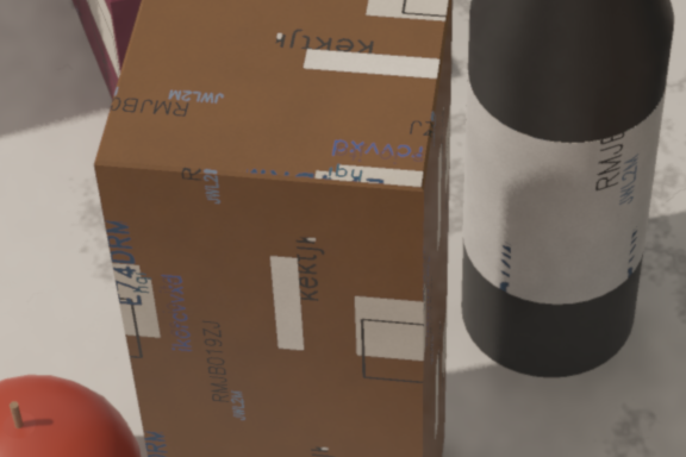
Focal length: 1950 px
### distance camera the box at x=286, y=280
47.7cm.

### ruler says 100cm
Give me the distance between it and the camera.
100cm.

